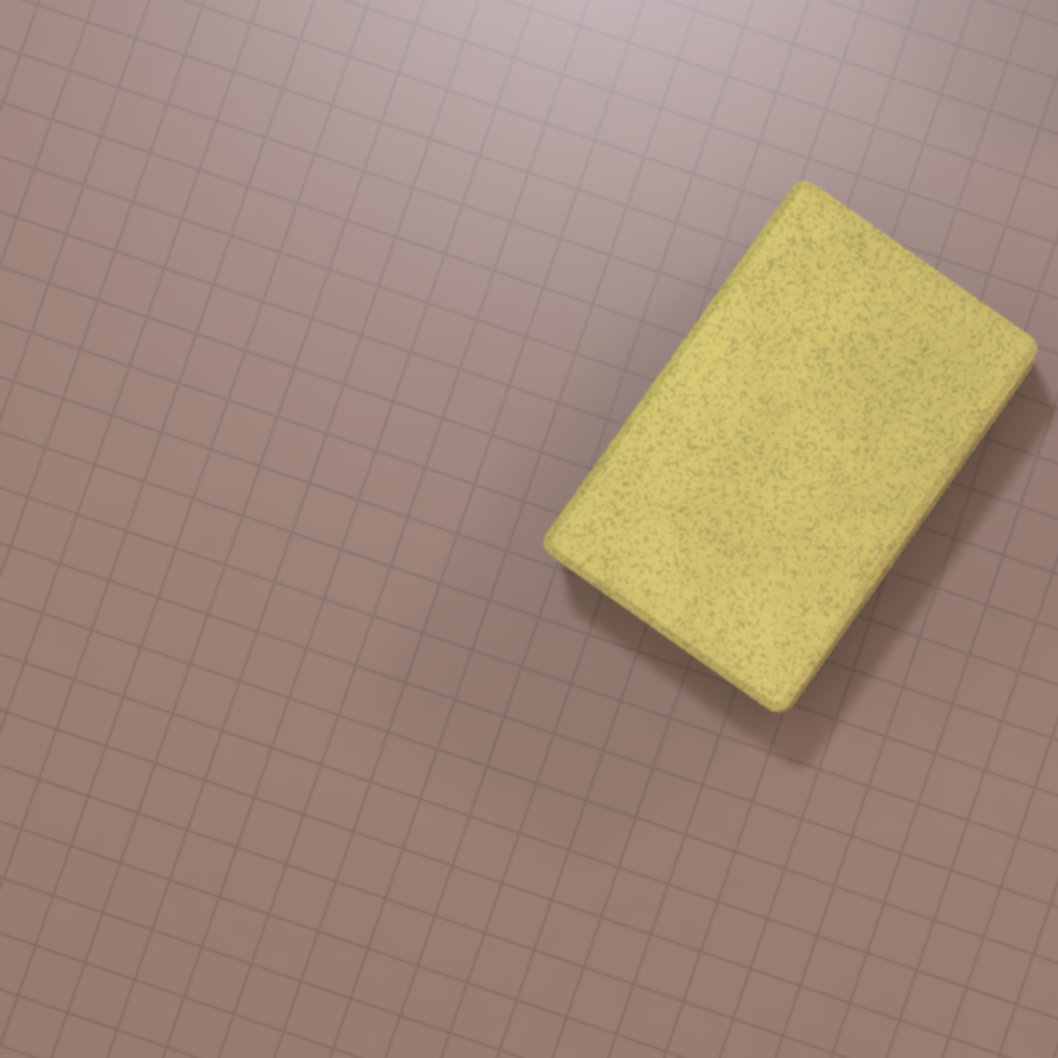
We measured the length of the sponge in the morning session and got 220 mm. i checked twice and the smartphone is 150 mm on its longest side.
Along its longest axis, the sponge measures 220 mm.
